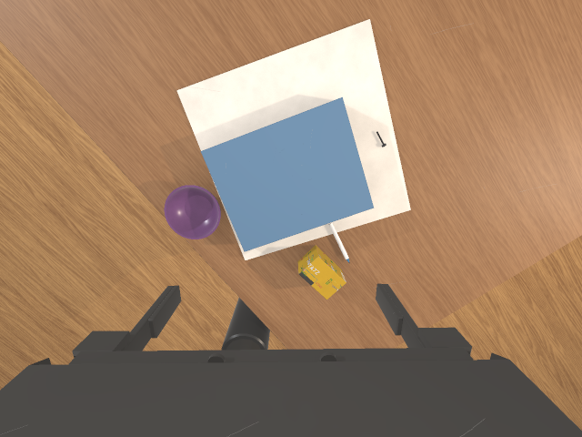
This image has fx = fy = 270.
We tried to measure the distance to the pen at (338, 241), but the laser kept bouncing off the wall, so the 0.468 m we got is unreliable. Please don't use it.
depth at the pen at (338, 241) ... 0.472 m
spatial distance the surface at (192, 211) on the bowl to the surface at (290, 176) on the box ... 0.184 m
